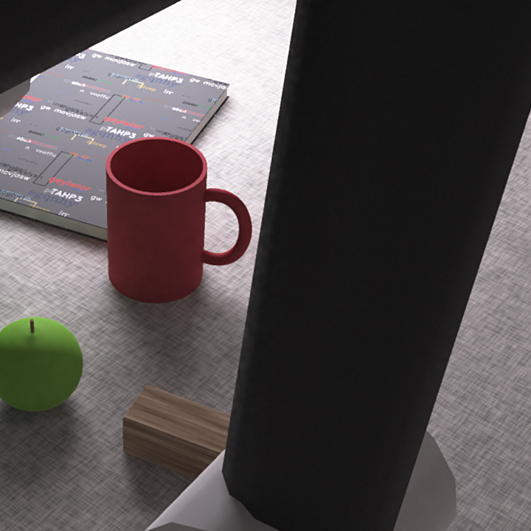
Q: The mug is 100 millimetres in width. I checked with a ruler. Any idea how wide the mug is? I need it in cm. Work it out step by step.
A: Physical size ≈ 10.0 cm (from the question)
Answer: 10.0 cm
